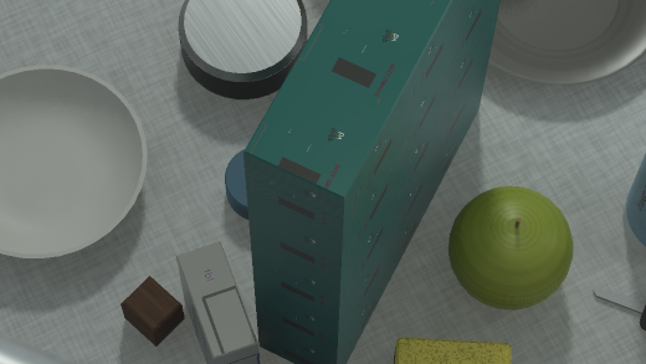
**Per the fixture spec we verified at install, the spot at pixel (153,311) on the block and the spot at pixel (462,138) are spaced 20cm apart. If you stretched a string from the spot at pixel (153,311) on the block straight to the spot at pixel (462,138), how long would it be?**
20cm

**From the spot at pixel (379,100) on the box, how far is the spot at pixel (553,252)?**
22cm

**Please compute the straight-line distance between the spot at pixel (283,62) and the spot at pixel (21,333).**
21cm

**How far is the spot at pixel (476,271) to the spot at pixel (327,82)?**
22cm

